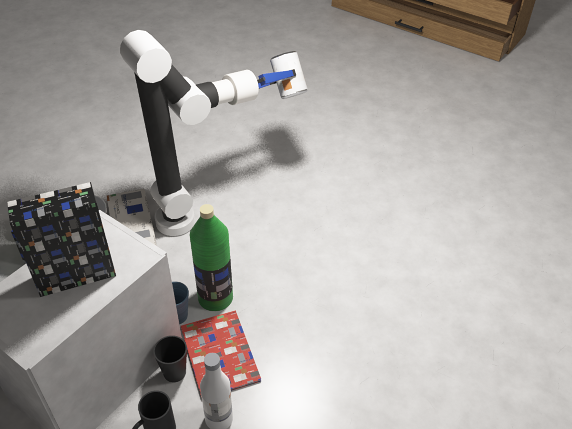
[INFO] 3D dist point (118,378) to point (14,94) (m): 1.29
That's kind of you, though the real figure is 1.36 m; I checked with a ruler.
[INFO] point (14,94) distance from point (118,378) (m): 1.36
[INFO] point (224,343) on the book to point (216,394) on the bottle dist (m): 0.26
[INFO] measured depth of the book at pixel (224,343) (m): 1.6
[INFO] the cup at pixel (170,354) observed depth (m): 1.54
